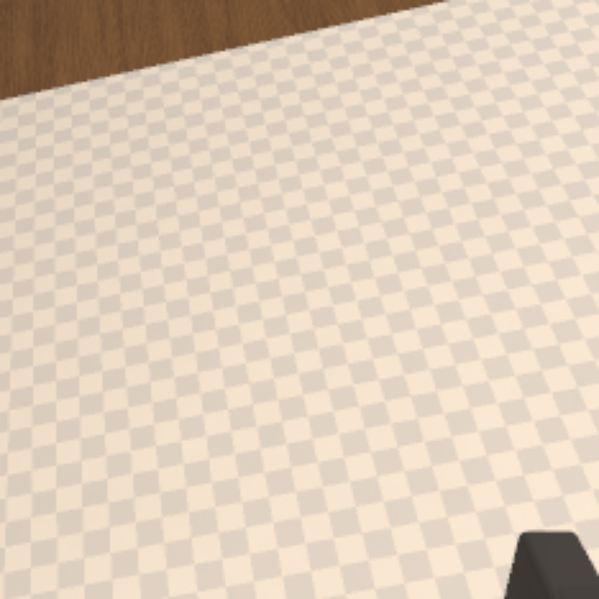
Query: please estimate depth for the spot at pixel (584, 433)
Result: Around 18.8 inches.
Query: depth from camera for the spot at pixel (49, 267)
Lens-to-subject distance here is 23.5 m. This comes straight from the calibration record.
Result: 23.5 m can't be right. It looks like about 23.5 inches.
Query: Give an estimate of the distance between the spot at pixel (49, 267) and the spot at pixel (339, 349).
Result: Around 9.2 inches.
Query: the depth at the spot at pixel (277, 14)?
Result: Around 72.8 inches.
